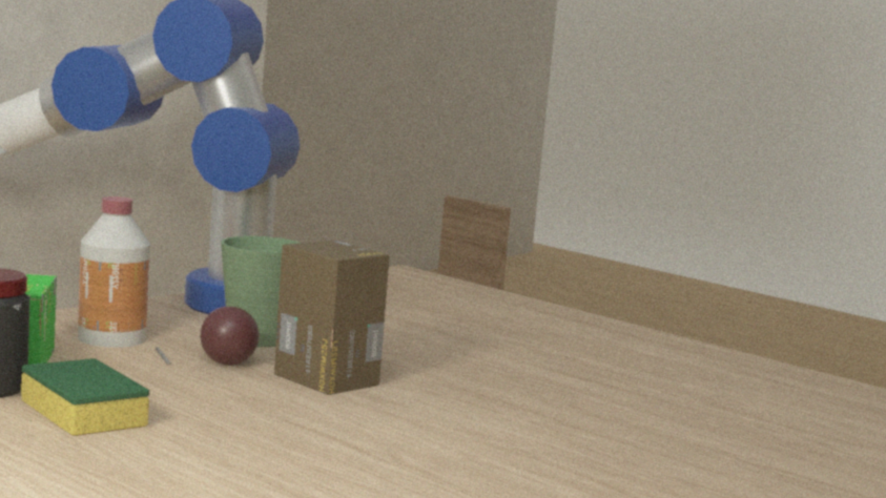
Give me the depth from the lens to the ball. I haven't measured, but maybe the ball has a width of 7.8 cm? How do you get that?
True size ~ 5.6 cm
Edge pixels: (208, 356), (250, 314)
Size in the image = sqrt((250 - 208)**2 + (356 - 314)**2) = 59 px
Focal length ~ 1440 px
Depth = focal length * true size / size in the image = 1440 * 5.6 / 59 = 136.7 cm
